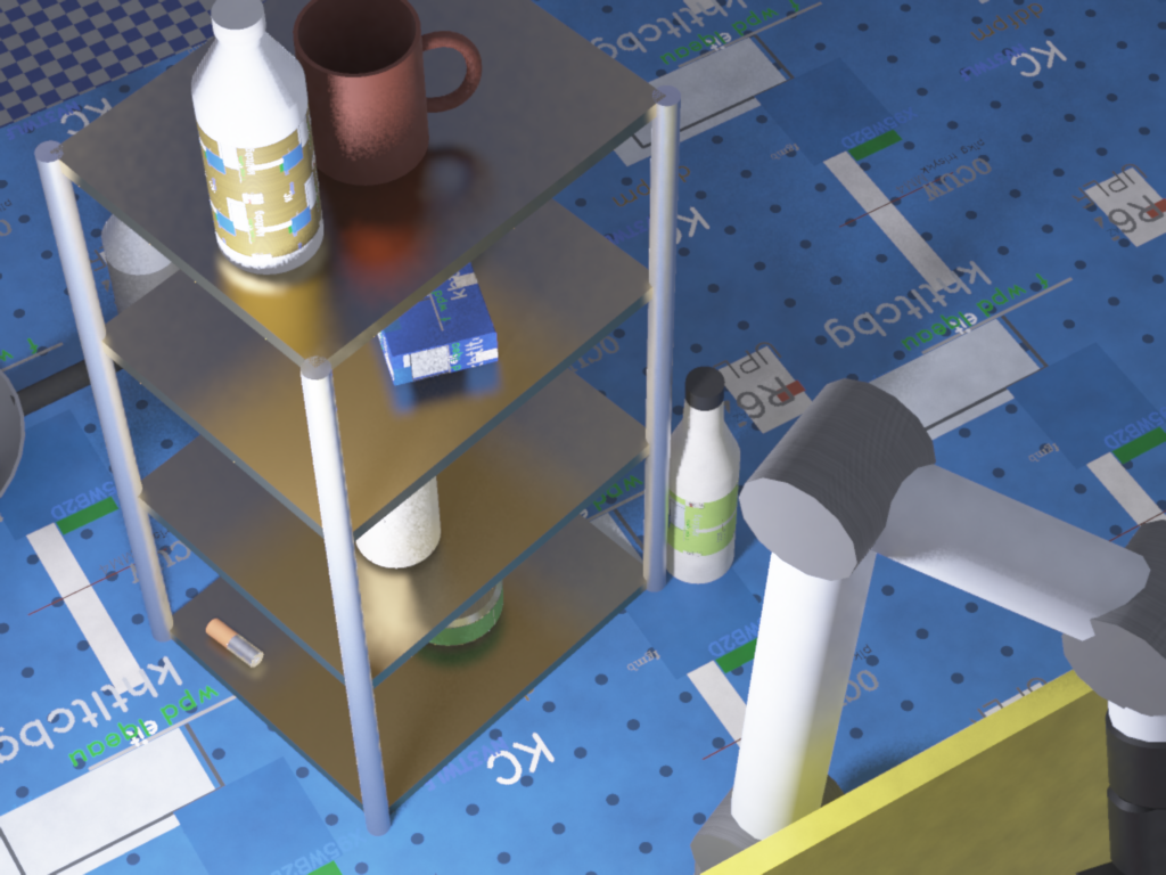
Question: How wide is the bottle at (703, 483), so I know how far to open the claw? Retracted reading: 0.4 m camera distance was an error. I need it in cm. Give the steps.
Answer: Distance from the camera ≈ 218.5 cm
Edge pixels: (670, 473), (738, 475)
Apparent size = √((738 − 670)² + (475 − 473)²) = 68 px
Focal length ≈ 2820 px
Actual size = distance from the camera × apparent size ÷ focal length = 218.5 × 68 ÷ 2820 = 5.3 cm
